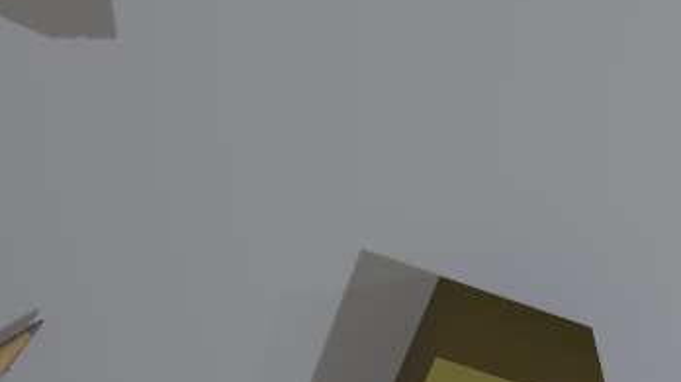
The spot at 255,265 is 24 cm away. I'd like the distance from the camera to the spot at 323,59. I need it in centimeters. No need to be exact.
22 cm
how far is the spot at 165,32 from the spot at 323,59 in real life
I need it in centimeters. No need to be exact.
4 cm
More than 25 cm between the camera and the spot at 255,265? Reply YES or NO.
NO
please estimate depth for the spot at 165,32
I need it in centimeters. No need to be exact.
22 cm
